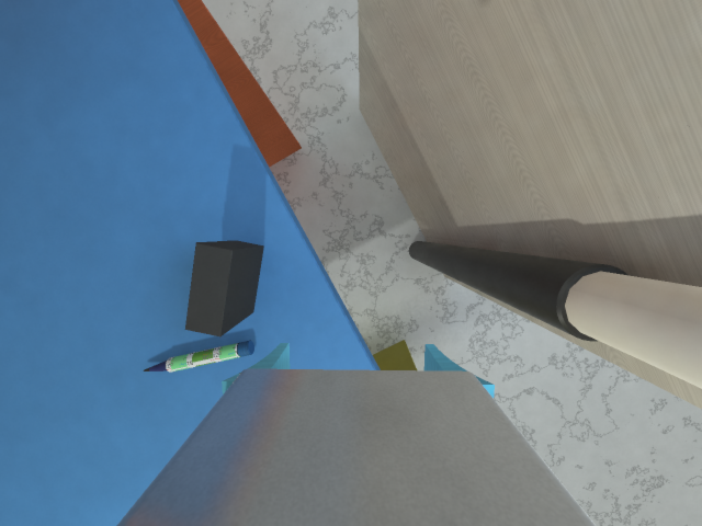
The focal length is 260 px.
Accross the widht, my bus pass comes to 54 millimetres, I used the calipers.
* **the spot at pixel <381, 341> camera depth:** 1279 millimetres
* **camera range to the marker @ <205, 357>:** 323 millimetres
